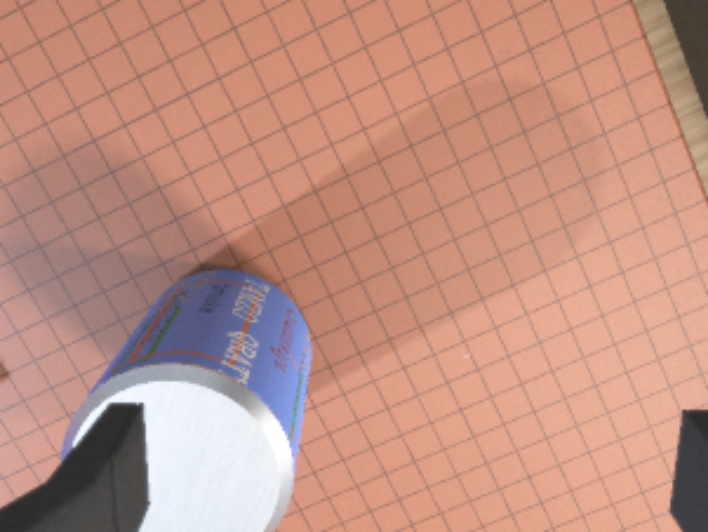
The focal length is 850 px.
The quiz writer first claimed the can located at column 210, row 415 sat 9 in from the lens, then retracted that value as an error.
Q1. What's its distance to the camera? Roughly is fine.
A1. 10 in

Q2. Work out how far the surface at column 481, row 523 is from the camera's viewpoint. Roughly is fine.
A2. 16 in

